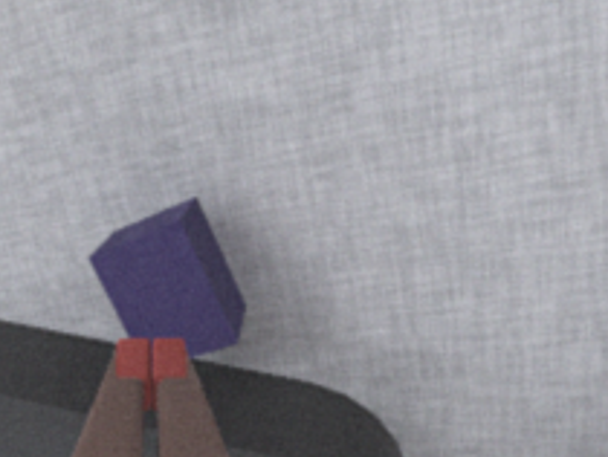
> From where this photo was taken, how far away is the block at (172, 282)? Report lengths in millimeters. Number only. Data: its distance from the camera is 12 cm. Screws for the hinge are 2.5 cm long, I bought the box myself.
120
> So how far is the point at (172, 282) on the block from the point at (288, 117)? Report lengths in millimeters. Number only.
42
